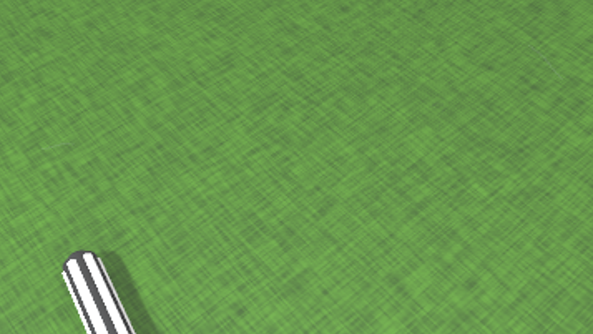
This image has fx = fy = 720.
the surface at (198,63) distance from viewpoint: 34.5 cm.
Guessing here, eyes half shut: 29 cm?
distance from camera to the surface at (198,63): 34.5 cm.
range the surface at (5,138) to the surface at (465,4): 23 cm.
